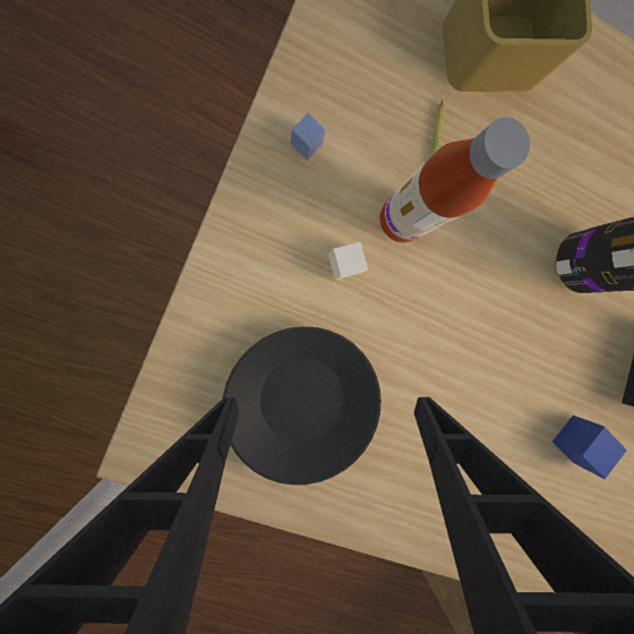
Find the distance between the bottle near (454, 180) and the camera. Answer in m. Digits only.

0.191

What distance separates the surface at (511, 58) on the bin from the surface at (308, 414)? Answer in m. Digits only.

0.404

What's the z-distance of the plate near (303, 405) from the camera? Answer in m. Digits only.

0.291

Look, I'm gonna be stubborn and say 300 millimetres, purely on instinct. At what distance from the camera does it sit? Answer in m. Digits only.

0.291

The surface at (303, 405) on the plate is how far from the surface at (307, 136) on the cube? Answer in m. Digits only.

0.264

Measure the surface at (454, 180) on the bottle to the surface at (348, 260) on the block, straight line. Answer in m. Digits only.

0.108

